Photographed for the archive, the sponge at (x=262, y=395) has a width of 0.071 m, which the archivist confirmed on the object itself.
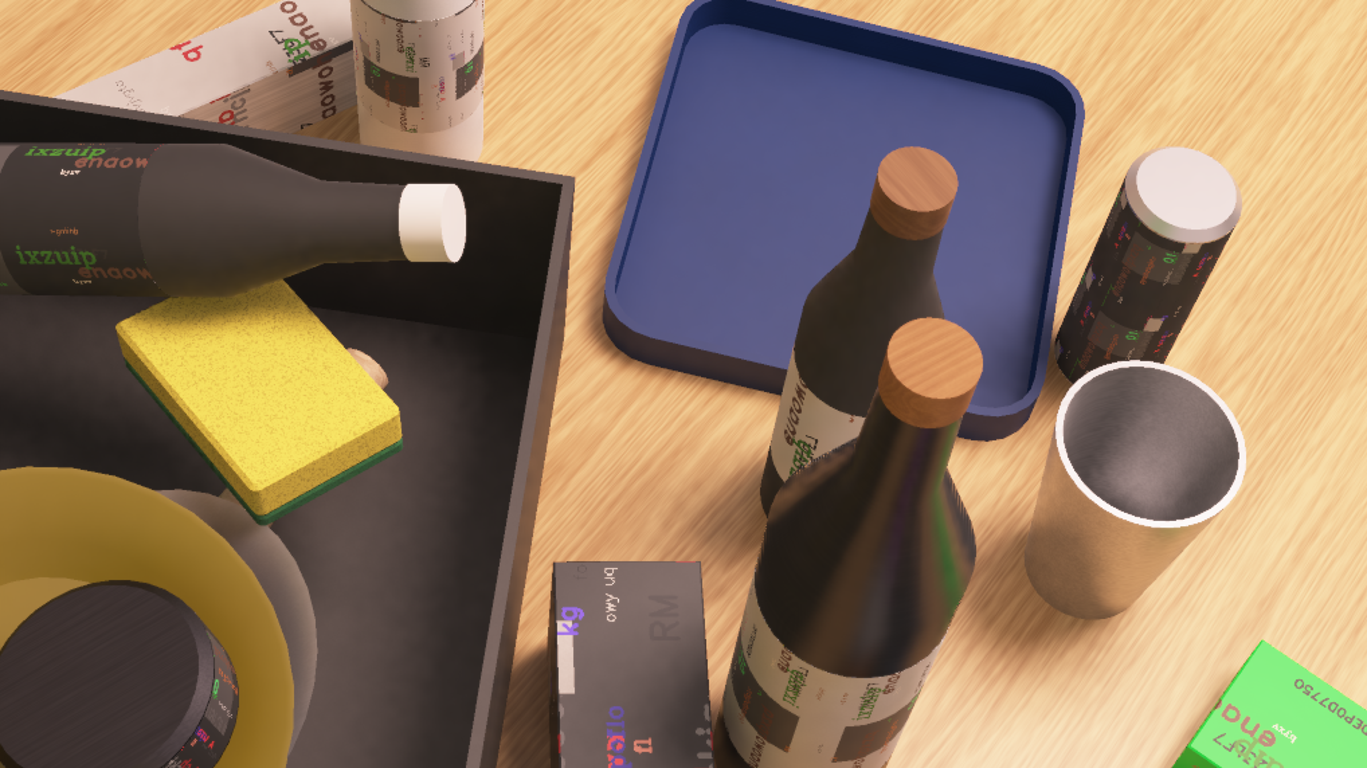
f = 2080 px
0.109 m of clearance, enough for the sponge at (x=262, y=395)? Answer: yep
